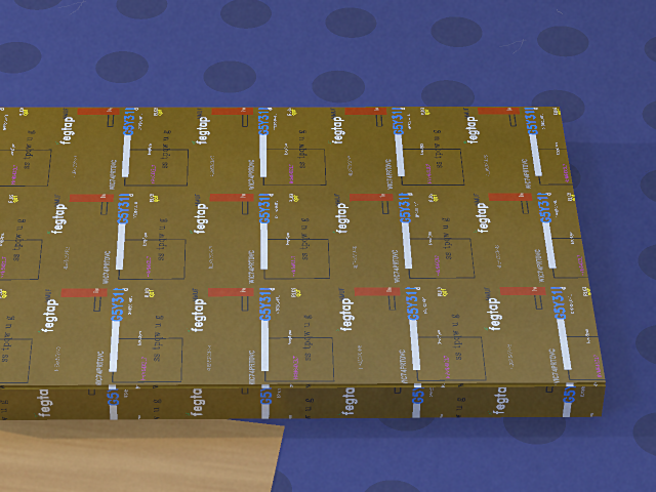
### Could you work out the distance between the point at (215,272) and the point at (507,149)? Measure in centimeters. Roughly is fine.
14 centimeters

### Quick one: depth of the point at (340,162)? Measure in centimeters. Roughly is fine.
92 centimeters

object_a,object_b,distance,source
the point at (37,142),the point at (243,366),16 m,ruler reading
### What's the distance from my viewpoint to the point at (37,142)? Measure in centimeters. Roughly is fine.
93 centimeters

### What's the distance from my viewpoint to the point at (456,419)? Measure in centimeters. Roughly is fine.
84 centimeters

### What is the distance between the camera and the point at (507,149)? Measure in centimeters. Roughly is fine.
93 centimeters

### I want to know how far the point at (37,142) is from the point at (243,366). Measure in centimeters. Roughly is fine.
Roughly 16 centimeters. The 16 m figure must have the wrong number or unit.

